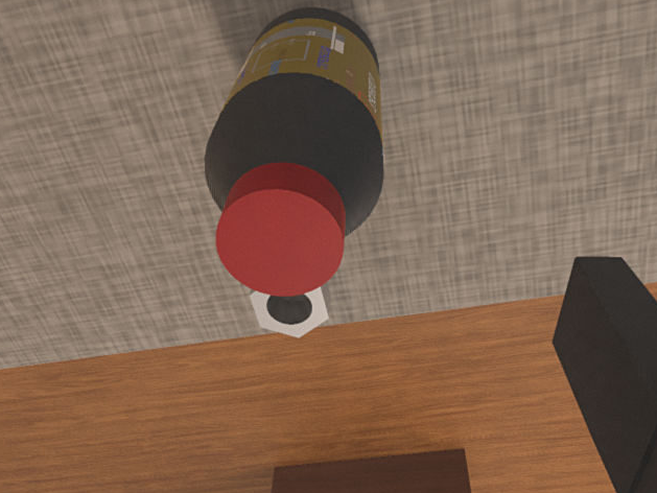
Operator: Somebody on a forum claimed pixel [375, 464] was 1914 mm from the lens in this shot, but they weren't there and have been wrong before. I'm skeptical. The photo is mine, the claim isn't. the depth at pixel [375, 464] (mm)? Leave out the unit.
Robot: 1708
